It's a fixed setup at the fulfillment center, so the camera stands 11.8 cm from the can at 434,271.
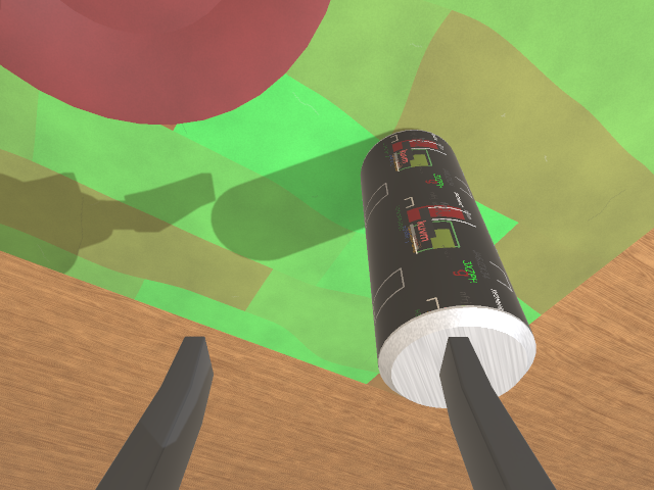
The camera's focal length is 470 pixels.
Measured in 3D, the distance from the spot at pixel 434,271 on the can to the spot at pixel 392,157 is 6.3 cm.
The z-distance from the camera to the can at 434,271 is 11.8 cm.
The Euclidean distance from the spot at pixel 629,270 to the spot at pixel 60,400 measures 161.2 cm.
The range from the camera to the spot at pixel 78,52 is 15.9 cm.
